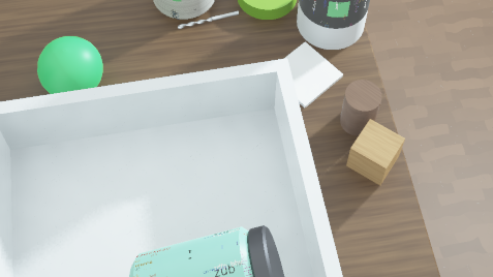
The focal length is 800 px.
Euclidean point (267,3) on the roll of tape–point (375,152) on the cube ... 22 cm
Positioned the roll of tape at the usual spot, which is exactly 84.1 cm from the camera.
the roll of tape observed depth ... 84.1 cm
